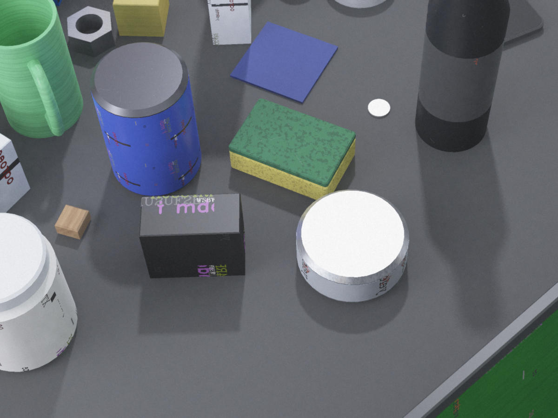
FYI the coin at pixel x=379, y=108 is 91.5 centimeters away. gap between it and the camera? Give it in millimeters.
915 mm
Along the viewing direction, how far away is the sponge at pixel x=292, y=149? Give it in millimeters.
~860 mm
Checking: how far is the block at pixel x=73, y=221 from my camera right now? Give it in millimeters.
~848 mm
